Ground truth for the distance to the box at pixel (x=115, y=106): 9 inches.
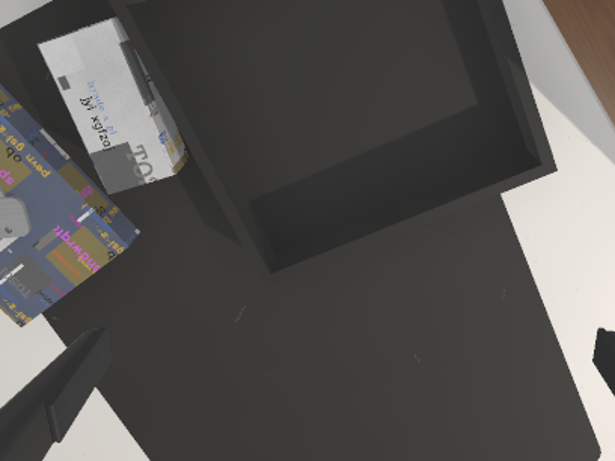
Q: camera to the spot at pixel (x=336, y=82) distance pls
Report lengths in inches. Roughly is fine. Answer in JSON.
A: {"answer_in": 10}
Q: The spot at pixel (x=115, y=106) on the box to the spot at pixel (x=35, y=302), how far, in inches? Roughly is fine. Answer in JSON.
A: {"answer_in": 4}
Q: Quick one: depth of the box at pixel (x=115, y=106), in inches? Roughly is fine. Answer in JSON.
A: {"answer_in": 9}
